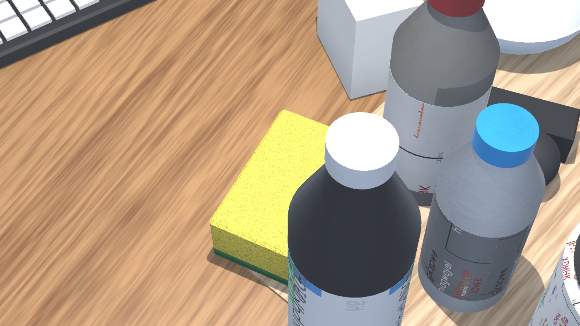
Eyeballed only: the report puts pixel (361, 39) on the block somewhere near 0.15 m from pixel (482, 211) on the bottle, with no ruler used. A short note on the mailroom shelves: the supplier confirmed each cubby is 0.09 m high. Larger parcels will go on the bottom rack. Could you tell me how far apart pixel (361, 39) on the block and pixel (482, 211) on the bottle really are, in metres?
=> 0.18 m
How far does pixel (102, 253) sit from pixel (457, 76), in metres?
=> 0.24 m
